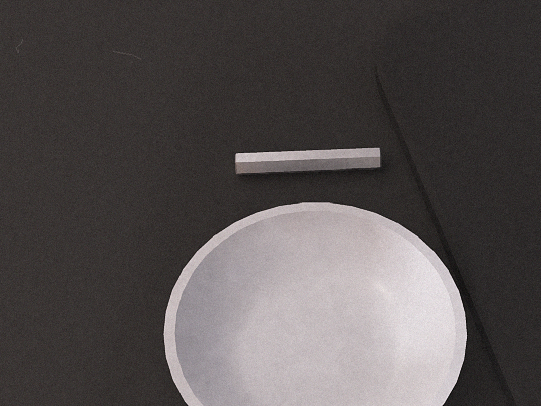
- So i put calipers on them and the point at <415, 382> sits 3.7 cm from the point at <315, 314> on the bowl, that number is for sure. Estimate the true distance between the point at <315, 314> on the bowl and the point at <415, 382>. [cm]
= 3.7
